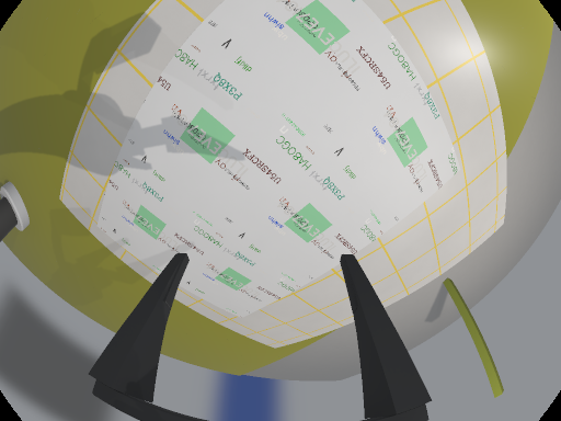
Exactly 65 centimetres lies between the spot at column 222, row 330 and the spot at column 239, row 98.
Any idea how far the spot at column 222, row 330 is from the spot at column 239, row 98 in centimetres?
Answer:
65
